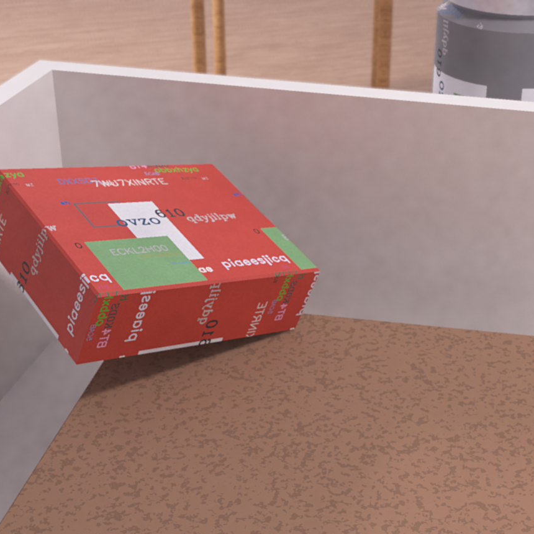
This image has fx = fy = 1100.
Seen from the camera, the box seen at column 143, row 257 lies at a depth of 35.6 centimeters.
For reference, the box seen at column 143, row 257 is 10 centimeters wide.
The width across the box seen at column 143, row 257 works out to 10 centimeters.
